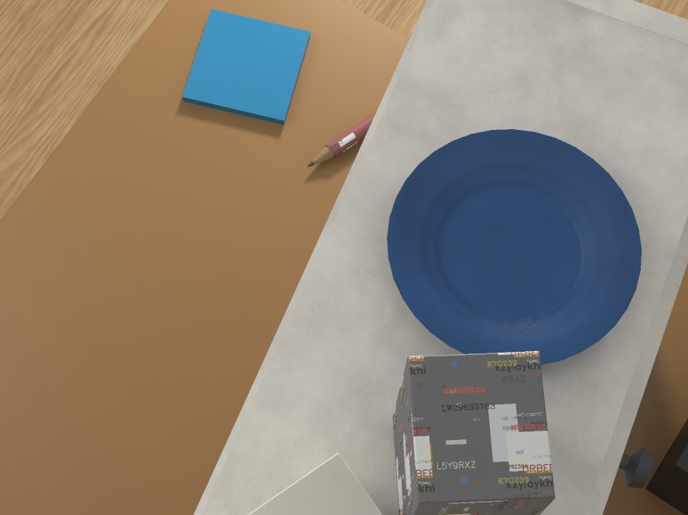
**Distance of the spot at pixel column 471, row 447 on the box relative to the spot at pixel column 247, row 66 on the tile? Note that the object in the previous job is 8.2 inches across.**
26.3 inches

